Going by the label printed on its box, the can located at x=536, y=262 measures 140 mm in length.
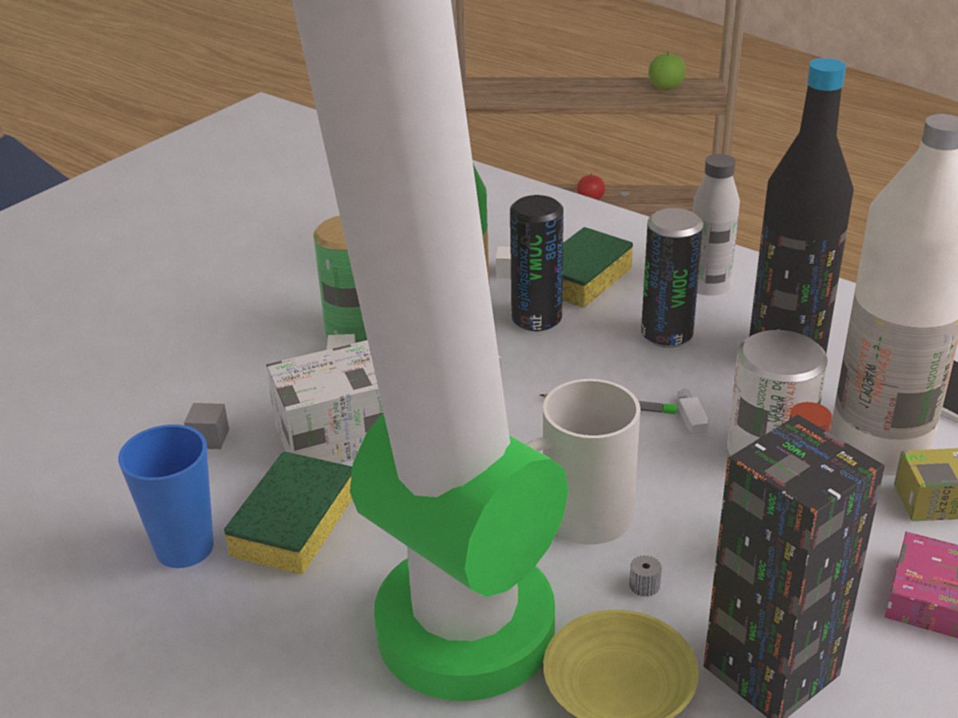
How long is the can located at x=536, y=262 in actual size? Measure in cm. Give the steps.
Actual size = 14.0 cm (as stated)
There's nothing to calculate: the length is 14.0 cm.
